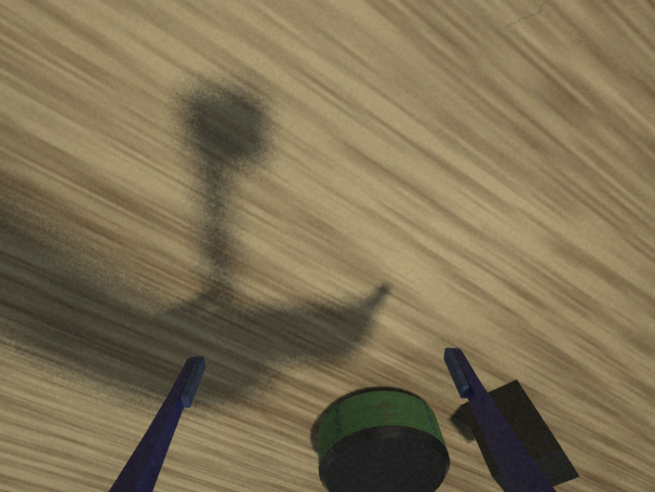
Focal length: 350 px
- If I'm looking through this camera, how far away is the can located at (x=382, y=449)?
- 21.3 centimetres.
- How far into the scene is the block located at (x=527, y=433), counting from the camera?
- 21.2 centimetres.
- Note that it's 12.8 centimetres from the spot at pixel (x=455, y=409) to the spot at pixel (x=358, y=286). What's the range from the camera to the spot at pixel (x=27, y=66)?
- 14.7 centimetres.
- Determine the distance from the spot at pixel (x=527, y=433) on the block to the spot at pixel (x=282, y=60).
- 24.4 centimetres.
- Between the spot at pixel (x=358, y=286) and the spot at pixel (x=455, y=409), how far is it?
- 12.8 centimetres.
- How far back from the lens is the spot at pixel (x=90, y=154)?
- 16.4 centimetres.
